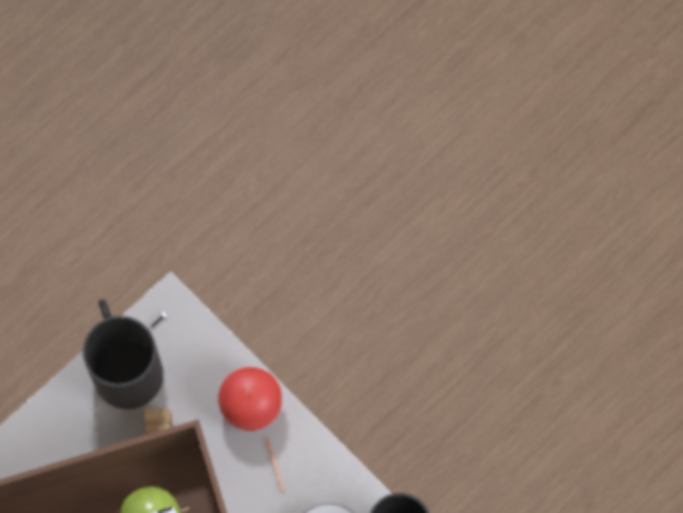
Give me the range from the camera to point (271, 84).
about 3.57 meters
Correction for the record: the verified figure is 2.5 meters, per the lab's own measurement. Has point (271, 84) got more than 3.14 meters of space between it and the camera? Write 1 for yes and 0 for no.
0
